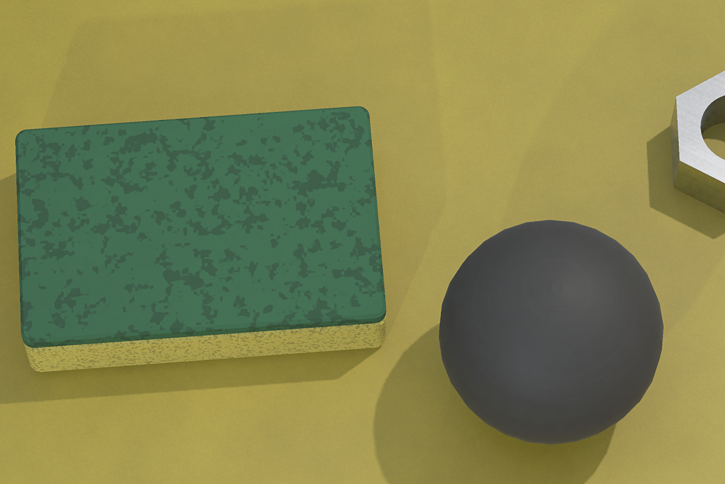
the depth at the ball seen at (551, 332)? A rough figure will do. Around 0.81 metres.
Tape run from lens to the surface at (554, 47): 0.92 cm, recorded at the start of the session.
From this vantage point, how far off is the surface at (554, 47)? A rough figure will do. Roughly 0.92 metres. The 0.92 cm figure must have the wrong number or unit.
